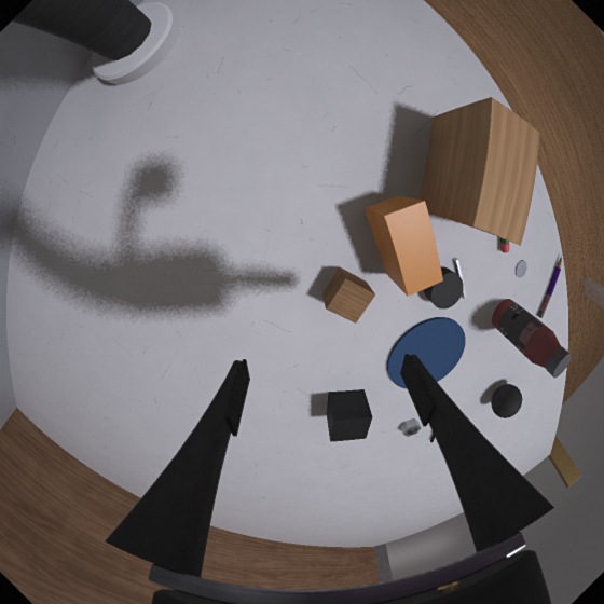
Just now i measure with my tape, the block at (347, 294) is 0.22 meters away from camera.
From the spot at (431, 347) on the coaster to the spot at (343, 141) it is 0.258 meters.
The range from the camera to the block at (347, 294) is 0.22 meters.
